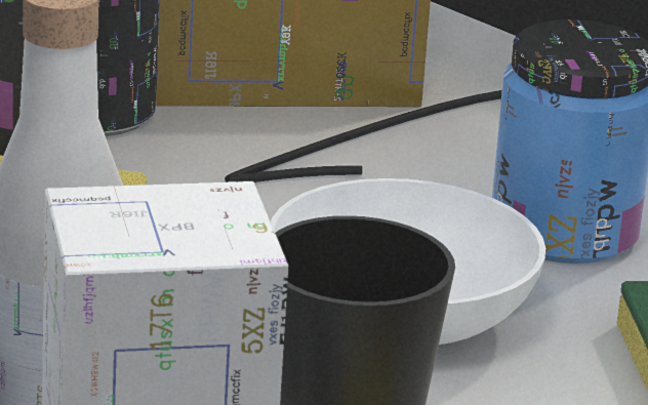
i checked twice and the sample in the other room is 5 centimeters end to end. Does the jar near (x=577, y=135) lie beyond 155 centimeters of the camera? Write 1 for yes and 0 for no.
0
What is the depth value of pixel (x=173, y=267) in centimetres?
92
